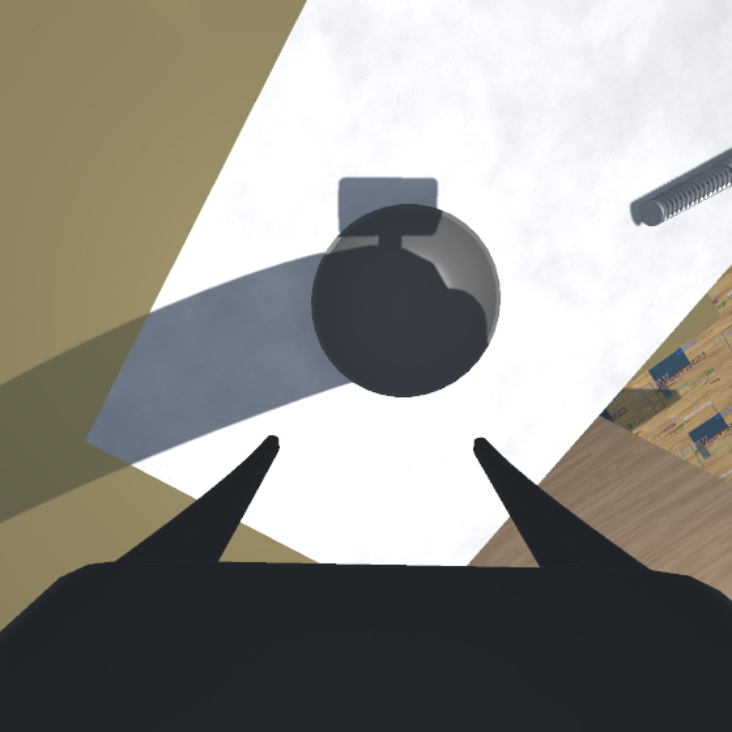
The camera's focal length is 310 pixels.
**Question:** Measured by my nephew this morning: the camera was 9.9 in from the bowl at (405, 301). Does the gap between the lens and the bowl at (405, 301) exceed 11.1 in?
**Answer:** no

